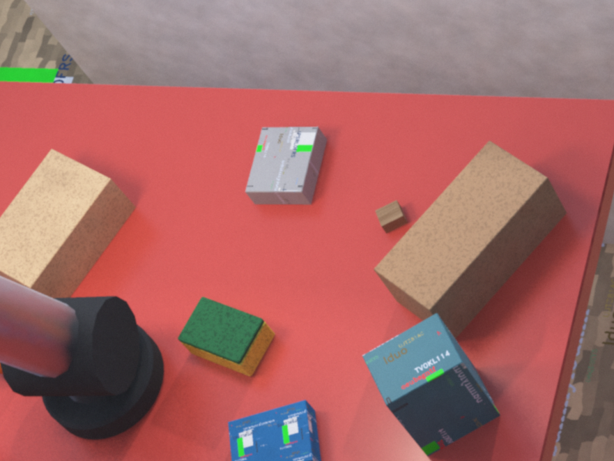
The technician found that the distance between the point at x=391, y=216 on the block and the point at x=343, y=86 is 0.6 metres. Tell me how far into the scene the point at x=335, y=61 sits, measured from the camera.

2.56 metres.

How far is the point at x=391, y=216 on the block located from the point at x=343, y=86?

0.6 metres.

